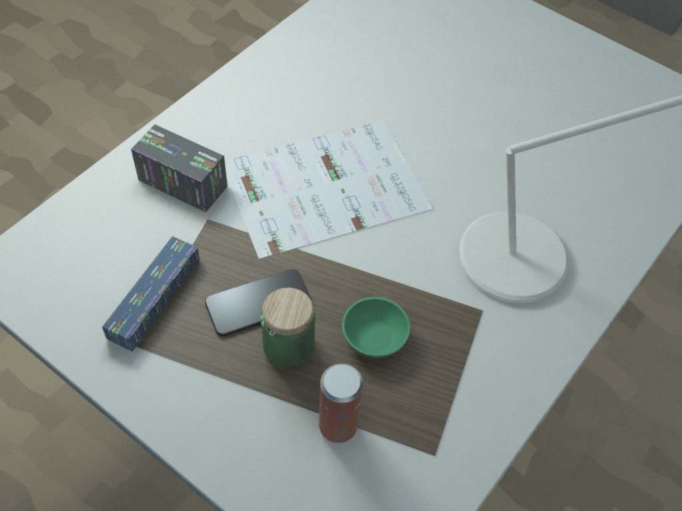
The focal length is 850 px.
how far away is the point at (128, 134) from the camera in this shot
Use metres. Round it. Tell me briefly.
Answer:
Looks like 2.27 metres.
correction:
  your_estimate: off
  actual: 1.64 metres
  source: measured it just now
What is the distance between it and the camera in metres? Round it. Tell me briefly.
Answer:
The depth is 1.64 metres.
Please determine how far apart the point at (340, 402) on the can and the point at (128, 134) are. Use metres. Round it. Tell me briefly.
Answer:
I get 1.04 metres.
